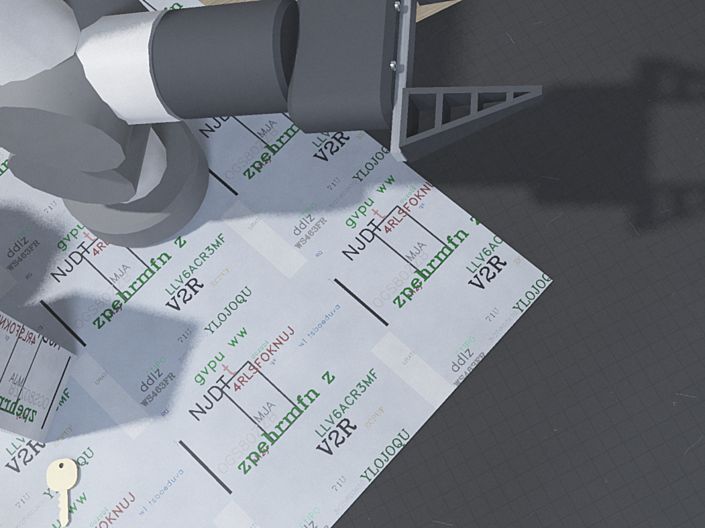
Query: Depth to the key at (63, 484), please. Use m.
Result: 0.664 metres.
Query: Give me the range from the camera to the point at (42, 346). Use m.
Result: 0.649 metres.
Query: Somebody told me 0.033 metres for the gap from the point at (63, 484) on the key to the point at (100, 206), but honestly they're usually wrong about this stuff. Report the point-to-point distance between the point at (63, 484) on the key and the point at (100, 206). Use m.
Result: 0.196 metres.
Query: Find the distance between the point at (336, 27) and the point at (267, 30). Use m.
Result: 0.036 metres.
